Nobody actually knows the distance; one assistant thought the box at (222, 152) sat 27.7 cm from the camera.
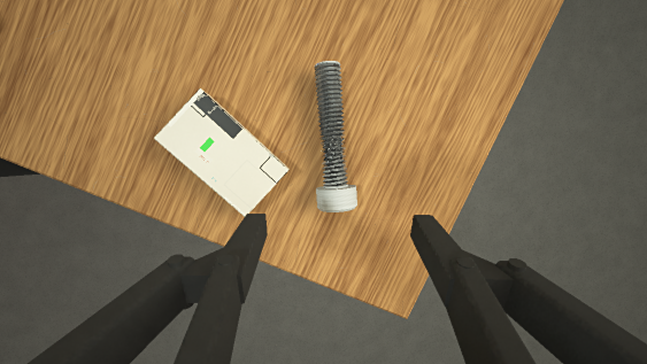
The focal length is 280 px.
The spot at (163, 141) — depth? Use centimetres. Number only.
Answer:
19
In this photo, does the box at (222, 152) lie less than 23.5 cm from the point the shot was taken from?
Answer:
yes
